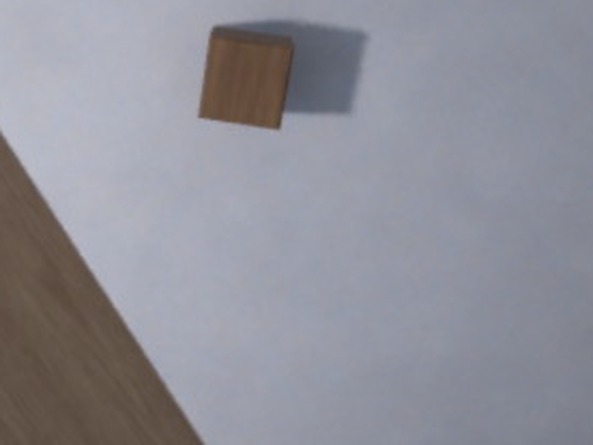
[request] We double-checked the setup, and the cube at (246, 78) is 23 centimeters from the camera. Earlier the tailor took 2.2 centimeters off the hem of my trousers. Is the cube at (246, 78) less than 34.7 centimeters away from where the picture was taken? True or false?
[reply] true
